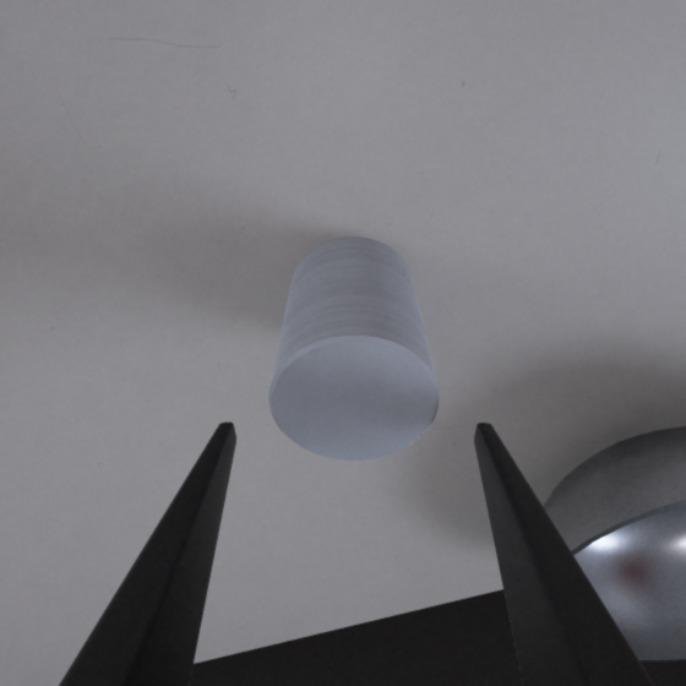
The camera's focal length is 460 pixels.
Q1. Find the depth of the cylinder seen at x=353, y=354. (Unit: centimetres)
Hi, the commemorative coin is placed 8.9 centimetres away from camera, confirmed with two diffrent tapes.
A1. 10.7 centimetres.

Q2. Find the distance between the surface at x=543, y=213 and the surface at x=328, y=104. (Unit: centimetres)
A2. 7.4 centimetres.

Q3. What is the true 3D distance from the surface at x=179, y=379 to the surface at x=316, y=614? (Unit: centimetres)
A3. 21.5 centimetres.

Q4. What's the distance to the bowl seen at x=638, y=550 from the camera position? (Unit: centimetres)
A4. 24.1 centimetres.

